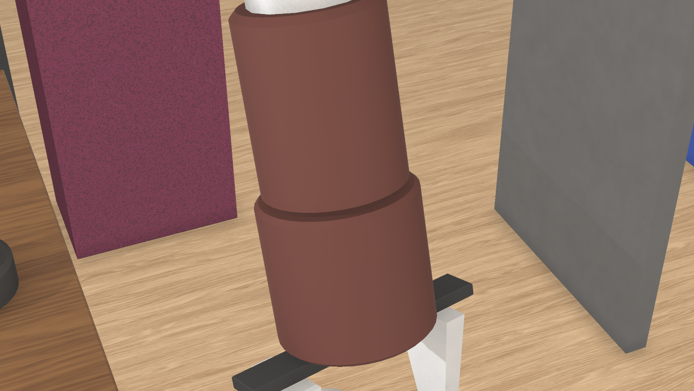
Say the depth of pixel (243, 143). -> Around 2531 mm
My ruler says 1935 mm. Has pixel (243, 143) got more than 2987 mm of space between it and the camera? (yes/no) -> No
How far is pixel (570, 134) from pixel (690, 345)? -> Around 341 mm
